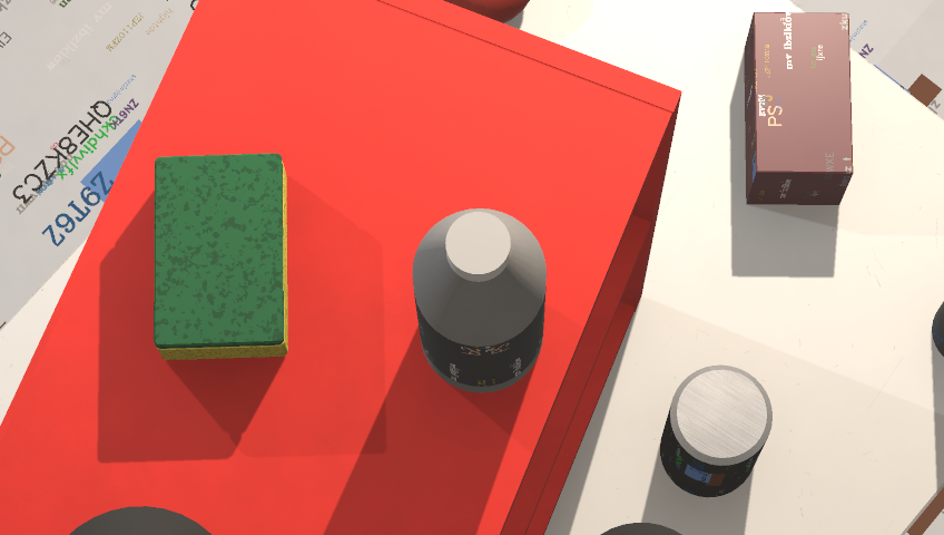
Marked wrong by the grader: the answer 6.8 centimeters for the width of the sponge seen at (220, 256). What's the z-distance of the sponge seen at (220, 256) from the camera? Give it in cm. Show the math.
Physical span ≈ 6.9 cm
Endpoints: (154, 257), (286, 255)
Span in the image = √((286 − 154)² + (257 − 255)²) = 132 px
Focal length ≈ 2530 px
Distance = focal length × physical span / span in the image = 2530 × 6.9 / 132 = 132.2 cm
